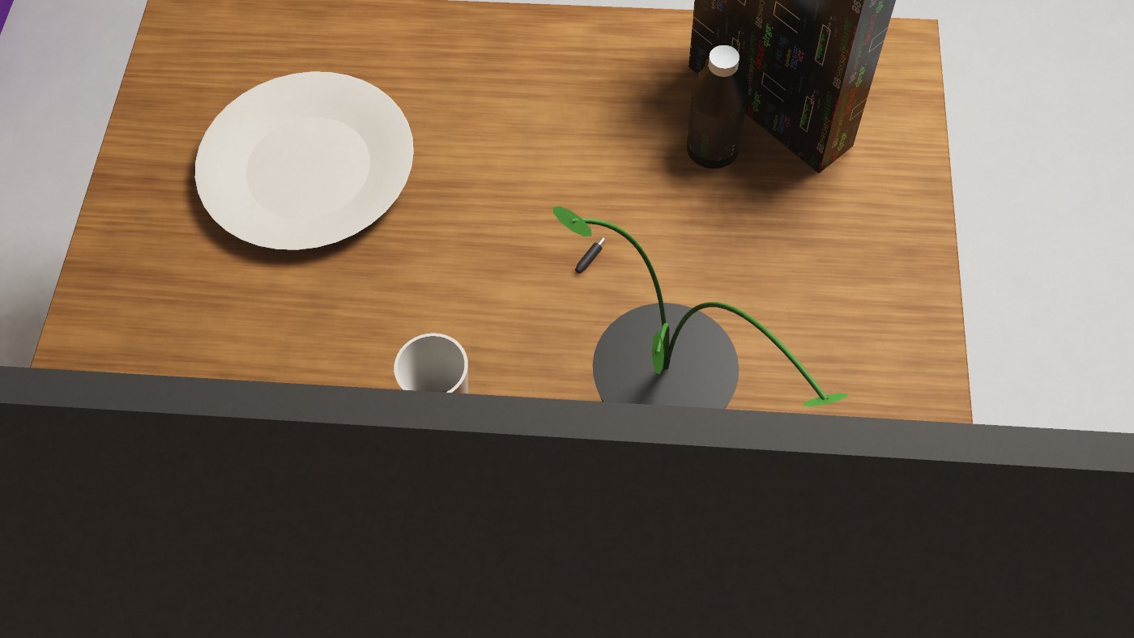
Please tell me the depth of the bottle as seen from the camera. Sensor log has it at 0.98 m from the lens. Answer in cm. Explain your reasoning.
Depth ≈ 98.0 cm (given)
There's nothing to calculate: the depth is 98.0 cm.
